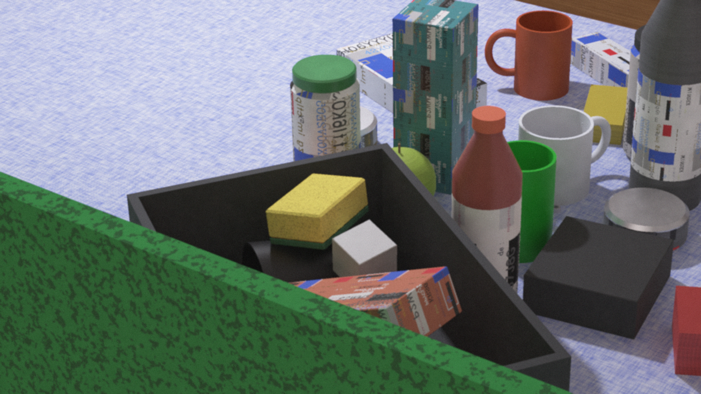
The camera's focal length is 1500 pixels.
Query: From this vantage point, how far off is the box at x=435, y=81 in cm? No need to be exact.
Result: Approximately 155 centimeters
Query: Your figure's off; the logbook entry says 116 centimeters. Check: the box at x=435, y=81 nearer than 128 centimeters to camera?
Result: Yes
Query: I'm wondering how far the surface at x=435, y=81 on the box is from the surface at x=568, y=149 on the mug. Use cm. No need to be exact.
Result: Approximately 12 centimeters
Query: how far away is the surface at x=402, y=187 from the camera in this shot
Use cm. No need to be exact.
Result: Approximately 106 centimeters
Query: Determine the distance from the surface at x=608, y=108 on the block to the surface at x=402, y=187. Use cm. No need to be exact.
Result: Approximately 30 centimeters
